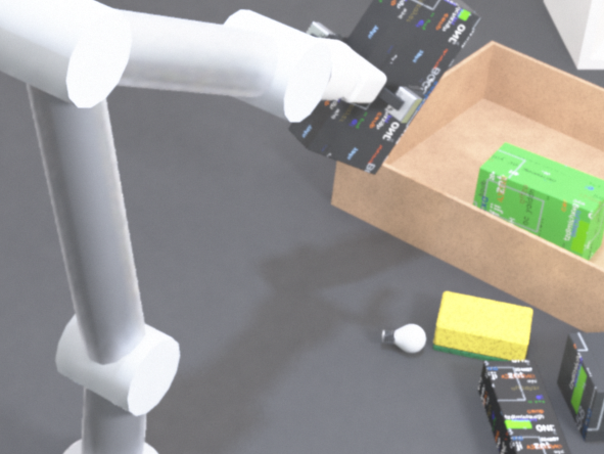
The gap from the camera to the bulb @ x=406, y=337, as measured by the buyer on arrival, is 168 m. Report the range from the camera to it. I think there's been a mix-up: it looks like 168 cm, not 168 m.
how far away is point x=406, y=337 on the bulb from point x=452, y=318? 5 cm
